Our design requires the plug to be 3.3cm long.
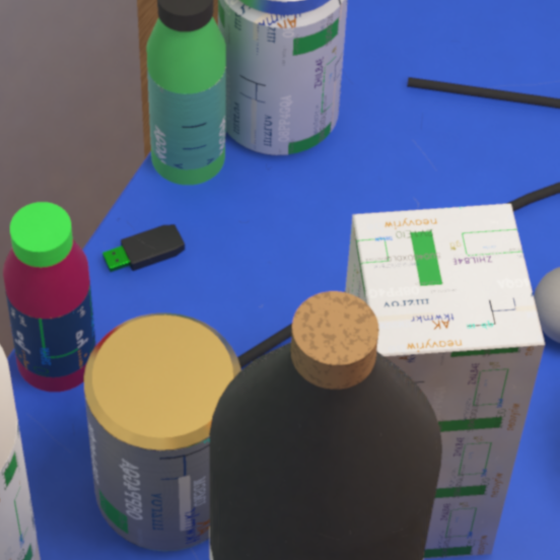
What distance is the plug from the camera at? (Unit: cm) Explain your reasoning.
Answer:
Physical size ~ 4.5 cm
Edges: (105, 262), (180, 236)
Size in the image = sqrt((180 - 105)**2 + (262 - 236)**2) = 79 px
Focal length ~ 1820 px
Depth = focal length * physical size / size in the image = 1820 * 4.5 / 79 = 103.7 cm
